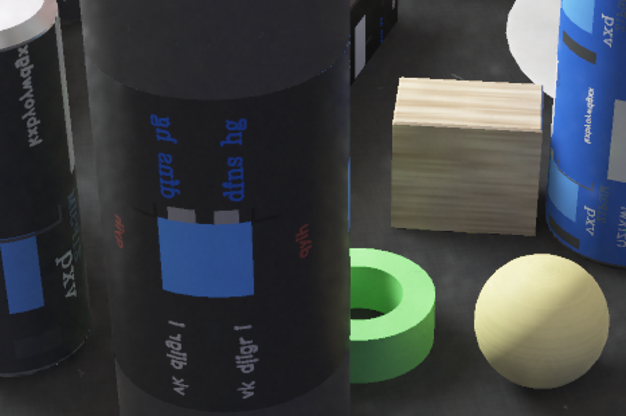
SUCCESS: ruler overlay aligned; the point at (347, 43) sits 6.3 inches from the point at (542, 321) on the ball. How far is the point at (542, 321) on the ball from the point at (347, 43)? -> 6.3 inches
